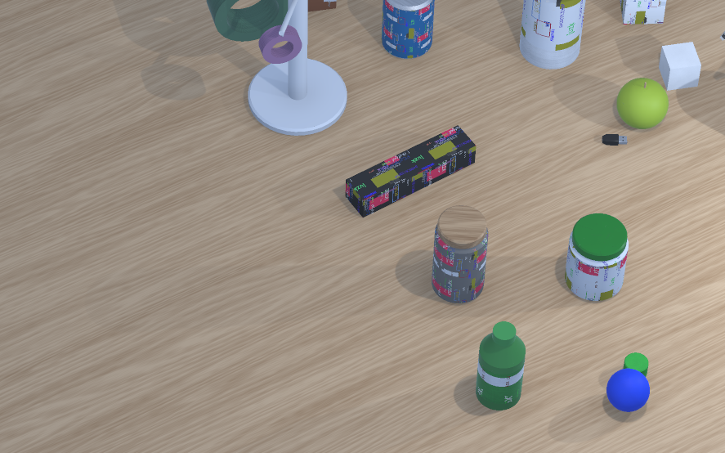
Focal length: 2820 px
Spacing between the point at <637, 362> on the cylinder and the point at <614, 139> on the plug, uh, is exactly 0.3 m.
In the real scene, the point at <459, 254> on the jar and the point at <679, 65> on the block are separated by 0.4 m, point to point.
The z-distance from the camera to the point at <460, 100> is 3 m.
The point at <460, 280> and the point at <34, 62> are 0.6 m apart.
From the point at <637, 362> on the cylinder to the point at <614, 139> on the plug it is 0.3 m.
